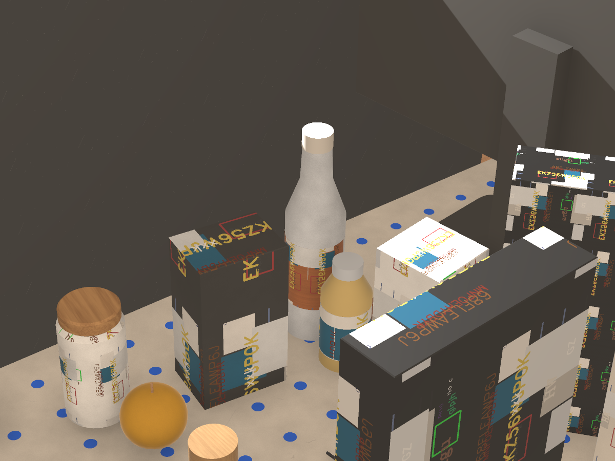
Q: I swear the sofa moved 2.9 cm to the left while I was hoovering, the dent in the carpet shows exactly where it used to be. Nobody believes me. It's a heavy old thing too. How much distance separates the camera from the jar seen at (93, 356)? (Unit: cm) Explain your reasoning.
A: True span ≈ 13.5 cm
Endpoints: (86, 287), (101, 428)
Span in the image = √((101 - 86)² + (428 - 287)²) = 142 px
Focal length ≈ 1300 px
Depth = focal length × true span / span in the image = 1300 × 13.5 / 142 = 123.6 cm
